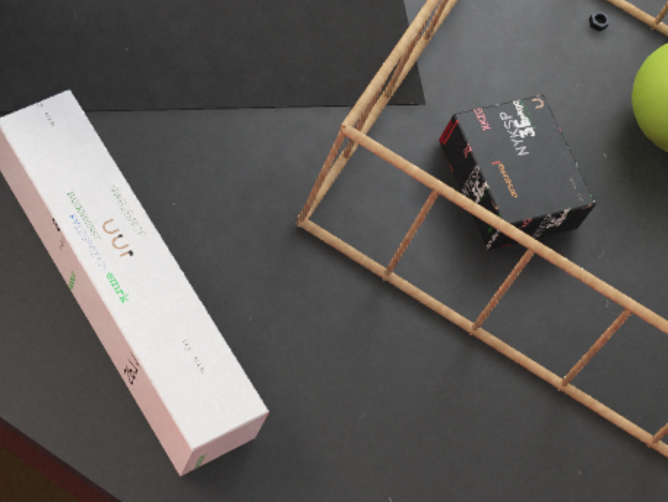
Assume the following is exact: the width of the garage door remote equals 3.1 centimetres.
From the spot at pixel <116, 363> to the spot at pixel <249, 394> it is 7.1 centimetres.
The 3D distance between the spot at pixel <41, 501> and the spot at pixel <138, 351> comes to 82 centimetres.
